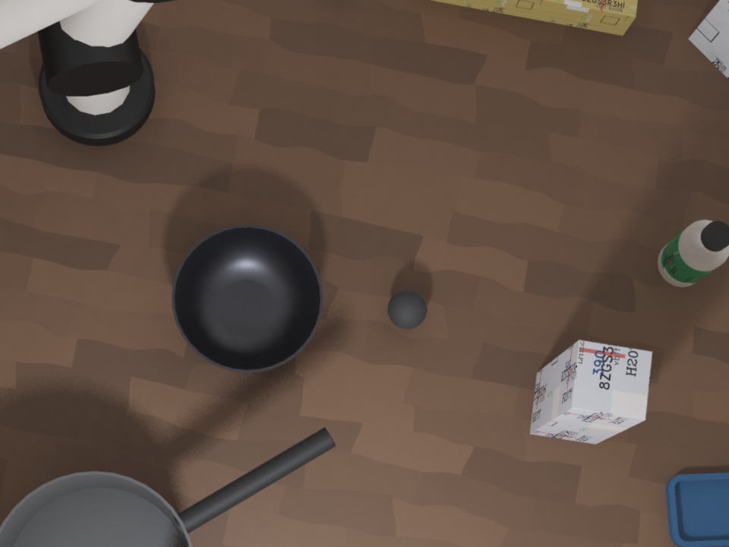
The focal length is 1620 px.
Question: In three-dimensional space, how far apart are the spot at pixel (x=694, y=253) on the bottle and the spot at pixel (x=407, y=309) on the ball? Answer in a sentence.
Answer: As the crow flies, the spot at pixel (x=694, y=253) on the bottle to the spot at pixel (x=407, y=309) on the ball is 1 ft.

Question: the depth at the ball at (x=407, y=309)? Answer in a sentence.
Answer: The camera sees the ball at (x=407, y=309) at a depth of 5.7 ft.

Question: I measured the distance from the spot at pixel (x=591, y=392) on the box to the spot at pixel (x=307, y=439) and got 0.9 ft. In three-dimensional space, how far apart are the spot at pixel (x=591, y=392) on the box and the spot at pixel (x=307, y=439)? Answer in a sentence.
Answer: Going straight from the spot at pixel (x=591, y=392) on the box to the spot at pixel (x=307, y=439) covers 0.9 ft.

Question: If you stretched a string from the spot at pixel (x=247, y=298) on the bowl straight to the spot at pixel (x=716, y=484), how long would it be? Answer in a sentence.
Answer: A string stretched from the spot at pixel (x=247, y=298) on the bowl to the spot at pixel (x=716, y=484) would measure 1.8 ft.

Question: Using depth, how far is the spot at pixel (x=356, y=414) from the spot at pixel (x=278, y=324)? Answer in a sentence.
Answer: The segment joining the spot at pixel (x=356, y=414) and the spot at pixel (x=278, y=324) has a length of 0.4 ft.

